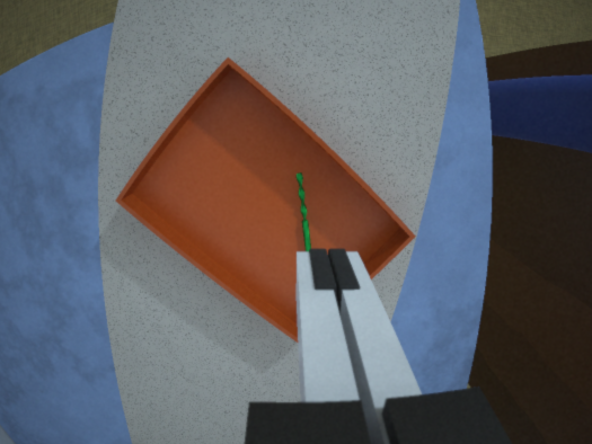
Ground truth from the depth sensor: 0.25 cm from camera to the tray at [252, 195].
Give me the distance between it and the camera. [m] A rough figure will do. 0.25 cm can't be right. It looks like about 0.25 m.
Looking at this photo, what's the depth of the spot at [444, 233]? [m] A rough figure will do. around 0.27 m
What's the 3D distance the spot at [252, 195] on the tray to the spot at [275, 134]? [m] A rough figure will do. around 0.05 m
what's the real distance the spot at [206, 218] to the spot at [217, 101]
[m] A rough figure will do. around 0.09 m
